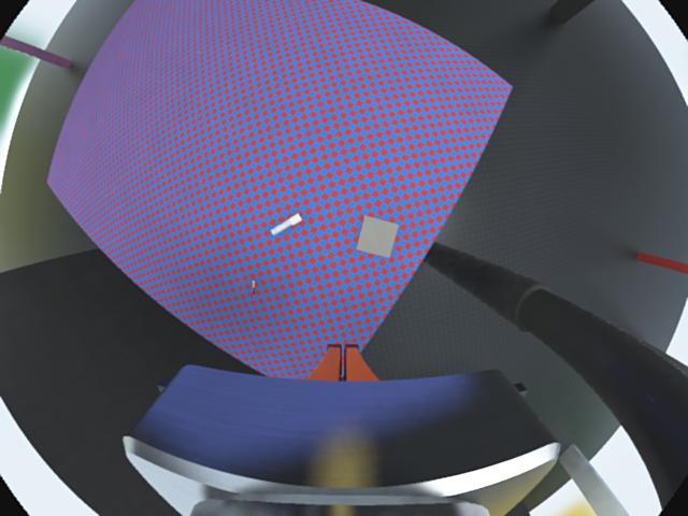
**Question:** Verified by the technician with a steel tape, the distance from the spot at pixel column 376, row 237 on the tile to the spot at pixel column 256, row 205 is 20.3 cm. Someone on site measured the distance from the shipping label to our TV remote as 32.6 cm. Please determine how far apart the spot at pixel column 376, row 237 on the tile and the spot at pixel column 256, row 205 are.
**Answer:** Going straight from the spot at pixel column 376, row 237 on the tile to the spot at pixel column 256, row 205 covers 20.3 cm.

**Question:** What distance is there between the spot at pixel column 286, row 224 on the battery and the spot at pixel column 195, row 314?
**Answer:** The Euclidean distance from the spot at pixel column 286, row 224 on the battery to the spot at pixel column 195, row 314 measures 26.7 cm.

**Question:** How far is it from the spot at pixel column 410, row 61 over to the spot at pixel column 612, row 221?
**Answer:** From the spot at pixel column 410, row 61 to the spot at pixel column 612, row 221 it is 200.8 cm.

